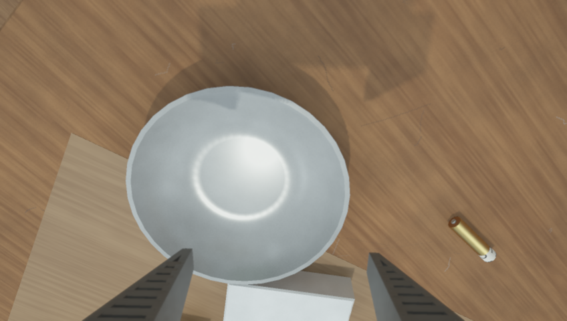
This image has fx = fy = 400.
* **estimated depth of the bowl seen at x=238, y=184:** 280 mm
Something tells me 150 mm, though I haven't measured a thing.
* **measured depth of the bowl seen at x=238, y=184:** 280 mm
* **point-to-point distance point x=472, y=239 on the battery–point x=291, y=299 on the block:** 139 mm
